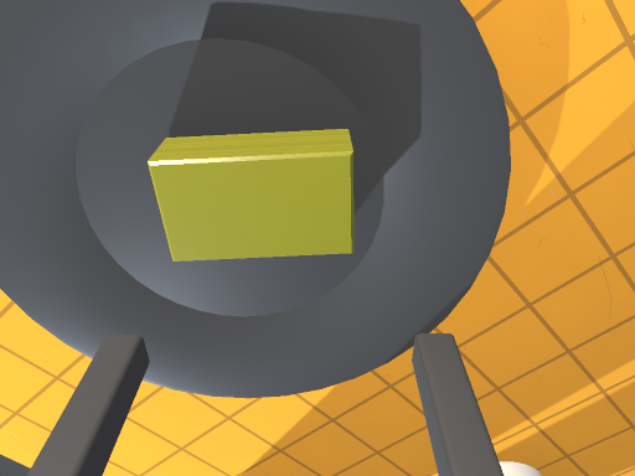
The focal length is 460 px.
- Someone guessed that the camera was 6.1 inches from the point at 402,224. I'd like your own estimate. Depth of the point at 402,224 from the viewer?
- Approximately 7.6 inches.
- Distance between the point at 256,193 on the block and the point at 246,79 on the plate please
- Approximately 1.6 inches.
